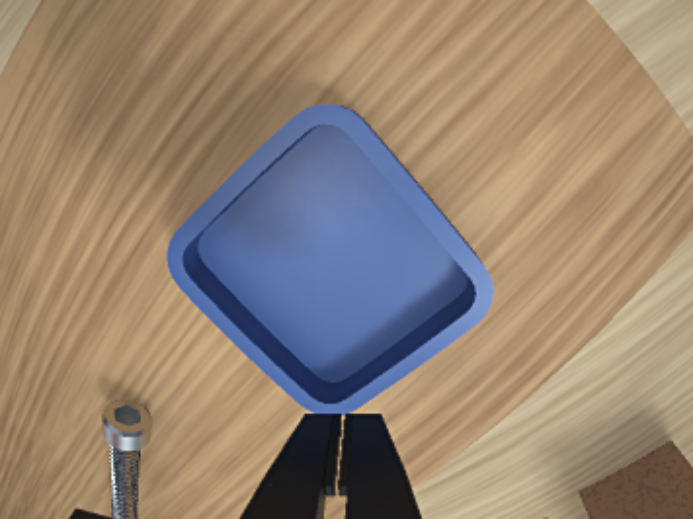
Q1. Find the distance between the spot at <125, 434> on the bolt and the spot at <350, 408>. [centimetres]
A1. 10.3

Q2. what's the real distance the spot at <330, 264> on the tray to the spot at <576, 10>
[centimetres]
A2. 13.2

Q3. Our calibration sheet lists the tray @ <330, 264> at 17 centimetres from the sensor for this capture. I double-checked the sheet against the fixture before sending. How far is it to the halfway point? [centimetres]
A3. 8.5

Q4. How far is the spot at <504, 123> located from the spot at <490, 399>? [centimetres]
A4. 11.9

